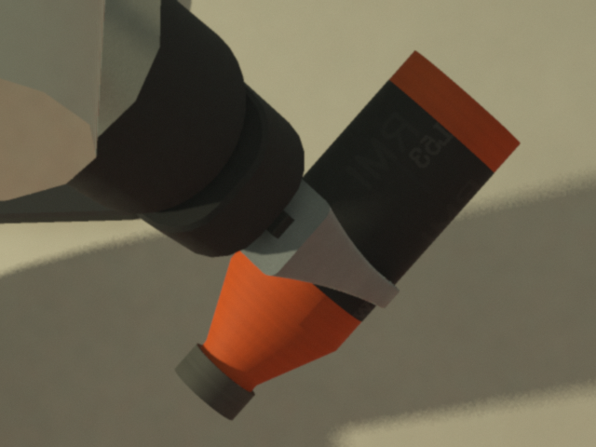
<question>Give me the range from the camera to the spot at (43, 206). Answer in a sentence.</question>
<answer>The depth at the spot at (43, 206) is 122.6cm.</answer>
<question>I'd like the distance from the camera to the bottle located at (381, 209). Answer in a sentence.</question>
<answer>The camera is separated from the bottle located at (381, 209) by 86.8cm.</answer>
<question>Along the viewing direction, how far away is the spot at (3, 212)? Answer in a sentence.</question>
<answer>The distance between the lens and the spot at (3, 212) is 123cm.</answer>
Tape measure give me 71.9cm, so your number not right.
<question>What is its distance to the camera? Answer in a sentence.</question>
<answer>The camera is separated from the spot at (3, 212) by 71.9cm.</answer>
